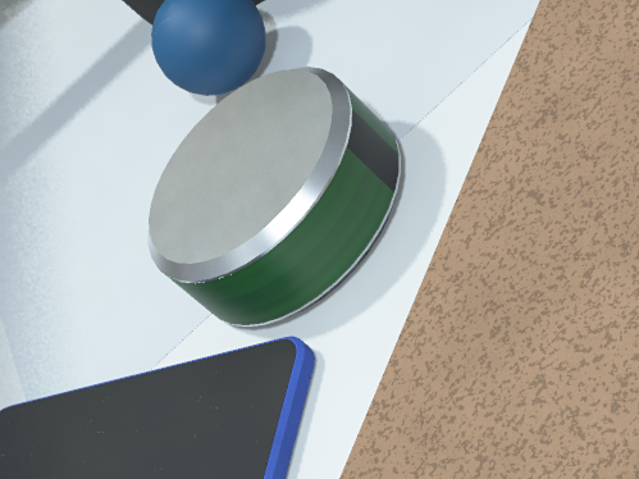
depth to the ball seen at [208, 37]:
26 inches
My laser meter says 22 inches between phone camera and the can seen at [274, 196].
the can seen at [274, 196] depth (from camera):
22 inches
